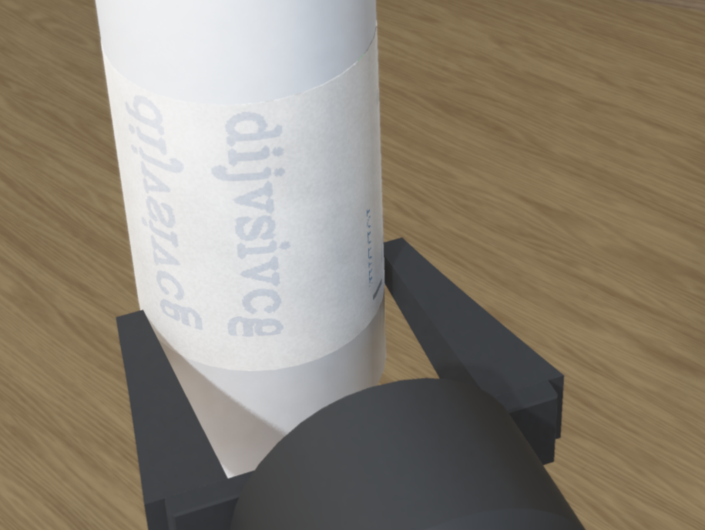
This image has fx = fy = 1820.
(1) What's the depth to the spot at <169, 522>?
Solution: approximately 15 inches
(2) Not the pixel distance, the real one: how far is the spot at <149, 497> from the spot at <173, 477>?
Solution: approximately 0.3 inches
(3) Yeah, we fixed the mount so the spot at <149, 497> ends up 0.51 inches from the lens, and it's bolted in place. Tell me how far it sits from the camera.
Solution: I think there's been a mix-up: it looks like 15 inches, not 0.51 inches.
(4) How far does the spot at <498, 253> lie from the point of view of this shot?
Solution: approximately 90.3 inches
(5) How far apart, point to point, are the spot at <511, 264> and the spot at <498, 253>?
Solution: approximately 1.2 inches
